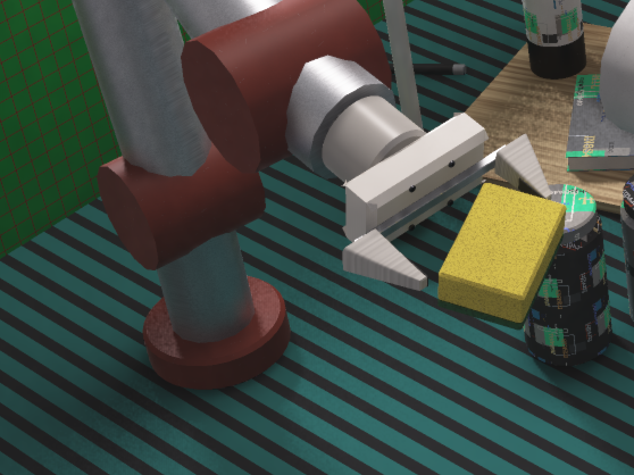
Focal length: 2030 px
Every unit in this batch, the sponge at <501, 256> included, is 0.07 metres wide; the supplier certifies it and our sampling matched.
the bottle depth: 2.39 metres
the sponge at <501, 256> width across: 0.07 metres
